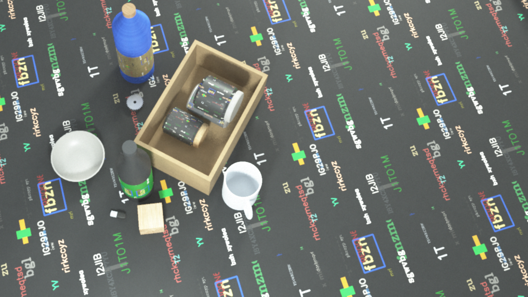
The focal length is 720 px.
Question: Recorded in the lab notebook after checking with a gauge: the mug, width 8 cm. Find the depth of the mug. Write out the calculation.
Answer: Physical size ≈ 8.0 cm (from the question)
Edges: (223, 183), (257, 193)
Apparent size = √((257 - 223)² + (193 - 183)²) = 35 px
Depth = focal length · physical size / apparent size = 720 · 8.0 / 35 = 164.6 cm
